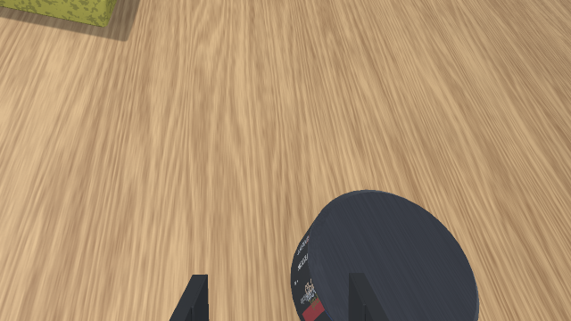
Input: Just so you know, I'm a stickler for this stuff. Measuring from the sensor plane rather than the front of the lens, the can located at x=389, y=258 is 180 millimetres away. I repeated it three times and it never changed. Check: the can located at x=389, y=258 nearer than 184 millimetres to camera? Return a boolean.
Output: True
